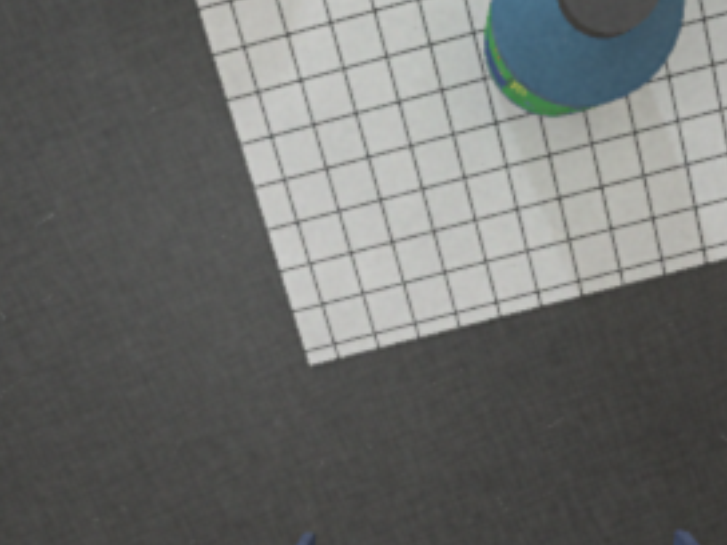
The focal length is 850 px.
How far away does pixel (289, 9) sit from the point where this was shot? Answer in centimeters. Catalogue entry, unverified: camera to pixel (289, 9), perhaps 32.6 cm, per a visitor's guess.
41.2
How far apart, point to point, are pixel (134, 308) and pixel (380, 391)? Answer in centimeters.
12.9
